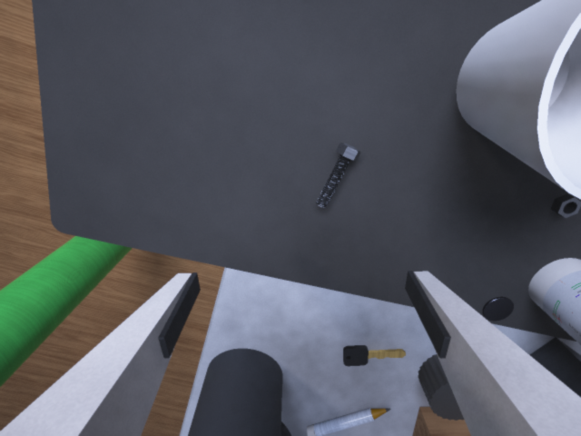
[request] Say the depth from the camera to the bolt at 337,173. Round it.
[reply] Roughly 7 inches.
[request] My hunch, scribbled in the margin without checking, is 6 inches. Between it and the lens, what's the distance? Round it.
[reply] I'd estimate 7 inches.
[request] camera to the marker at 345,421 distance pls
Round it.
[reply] The camera is 12 inches from the marker at 345,421.
